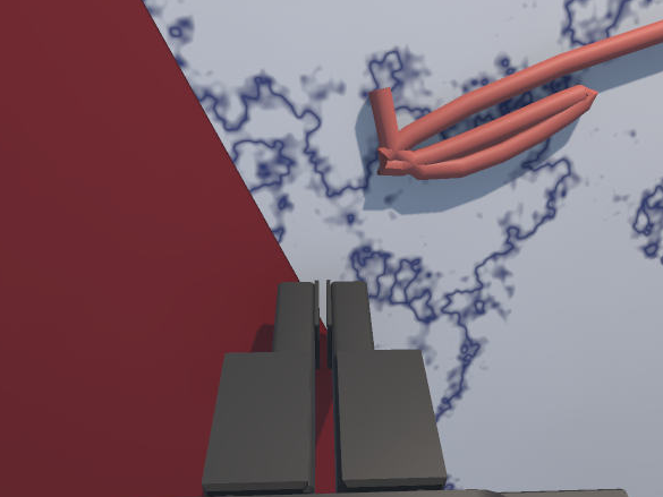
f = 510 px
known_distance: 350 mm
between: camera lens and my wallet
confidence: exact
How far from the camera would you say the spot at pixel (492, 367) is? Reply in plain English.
Depth: 174 mm.
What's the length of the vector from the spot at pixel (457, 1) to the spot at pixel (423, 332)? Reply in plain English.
Somewhere around 100 mm.
